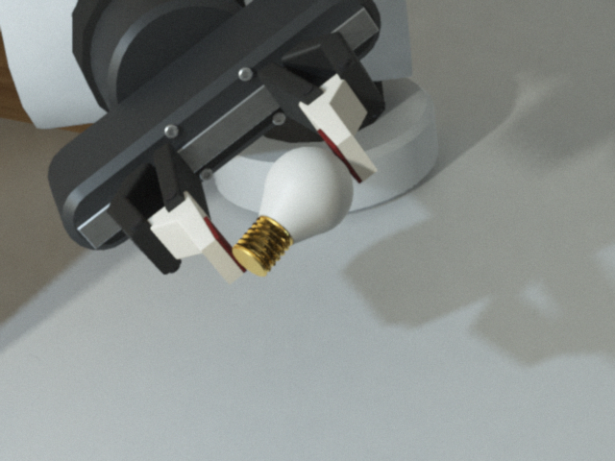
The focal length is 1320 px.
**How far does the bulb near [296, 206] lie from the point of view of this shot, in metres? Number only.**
0.404

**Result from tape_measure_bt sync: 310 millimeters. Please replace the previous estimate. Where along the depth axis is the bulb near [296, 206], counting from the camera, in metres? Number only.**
0.31

